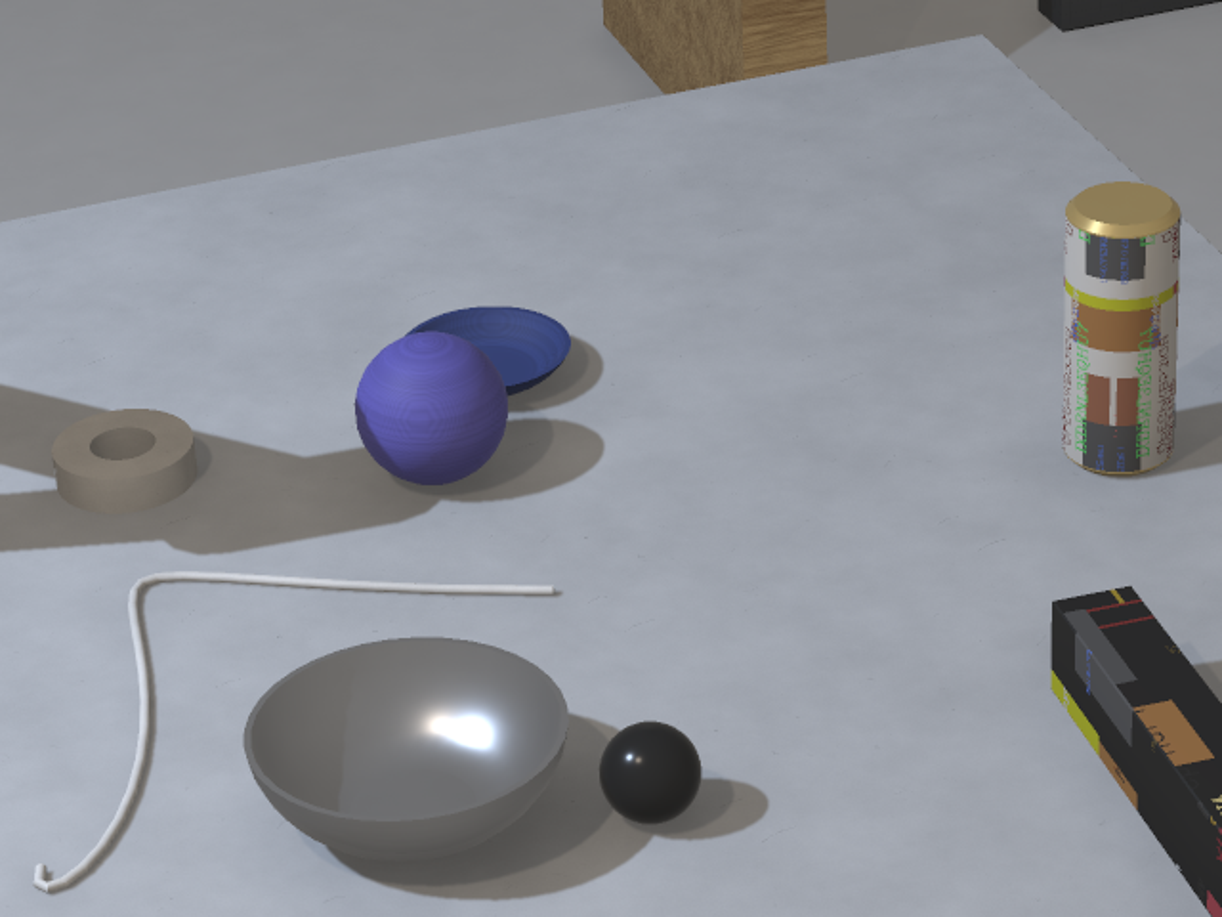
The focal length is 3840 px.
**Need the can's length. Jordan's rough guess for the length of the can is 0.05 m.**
about 0.14 m

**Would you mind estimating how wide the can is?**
about 0.05 m

